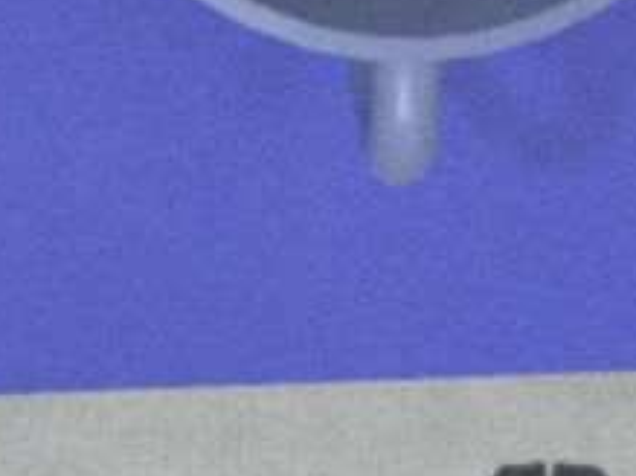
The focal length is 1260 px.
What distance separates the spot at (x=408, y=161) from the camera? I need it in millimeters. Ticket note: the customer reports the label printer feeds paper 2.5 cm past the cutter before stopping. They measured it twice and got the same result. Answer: 180 mm
